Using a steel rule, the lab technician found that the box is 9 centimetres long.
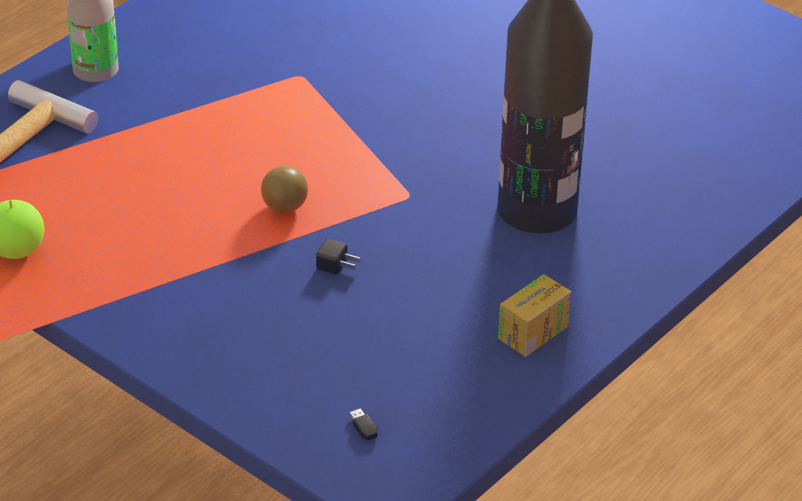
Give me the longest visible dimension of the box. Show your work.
True size ≈ 9.0 cm (as stated)
Answer: 9.0 cm
